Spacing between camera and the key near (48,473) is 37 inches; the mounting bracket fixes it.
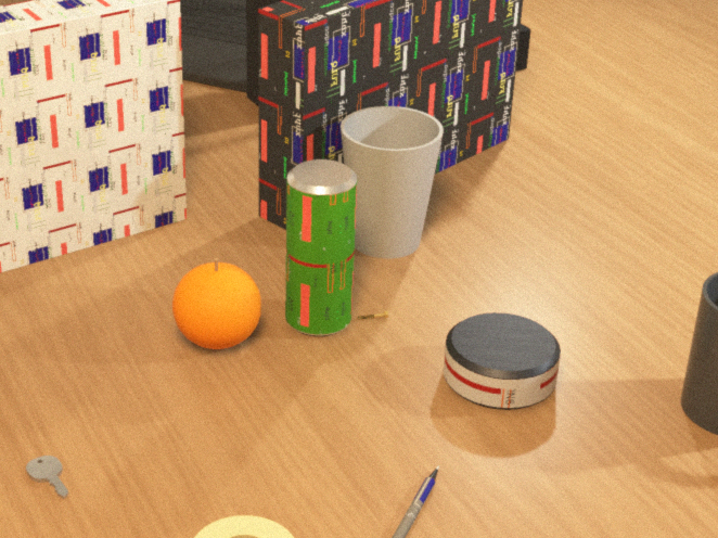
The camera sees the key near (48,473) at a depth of 37 inches.
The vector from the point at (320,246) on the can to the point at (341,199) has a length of 1.7 inches.
